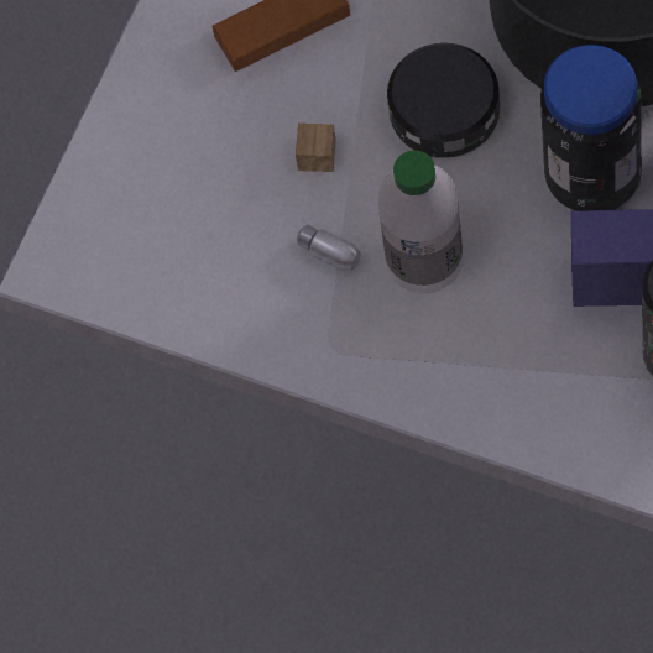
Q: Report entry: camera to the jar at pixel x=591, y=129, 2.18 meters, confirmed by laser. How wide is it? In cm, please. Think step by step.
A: Distance ≈ 218.0 cm (given)
Endpoints: (541, 129), (641, 125)
Size in pixels = √((641 - 541)² + (129 - 125)²) = 100 px
Focal length ≈ 4080 px
Physical size = distance · size in pixels / focal length = 218.0 · 100 / 4080 = 5.3 cm
